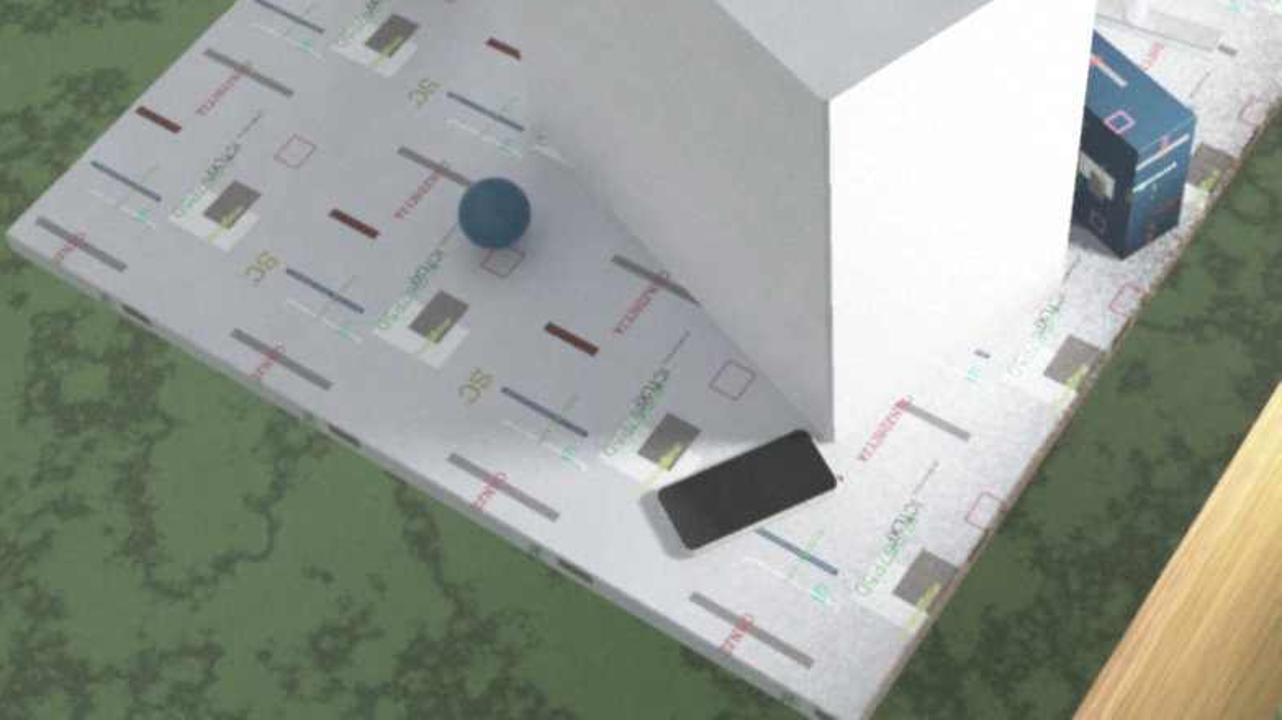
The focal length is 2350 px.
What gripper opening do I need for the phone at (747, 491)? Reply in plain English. roughly 0.07 metres
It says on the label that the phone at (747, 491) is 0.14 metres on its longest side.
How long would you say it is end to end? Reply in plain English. According to the information above, 0.14 metres.
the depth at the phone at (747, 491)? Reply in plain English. 1.9 metres from the camera.
